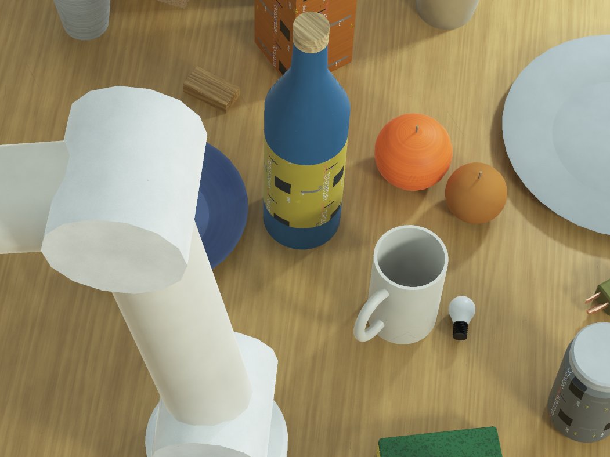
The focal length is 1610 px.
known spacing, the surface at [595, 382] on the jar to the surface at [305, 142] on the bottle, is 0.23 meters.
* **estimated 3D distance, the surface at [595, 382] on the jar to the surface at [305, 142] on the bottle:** 0.23 meters
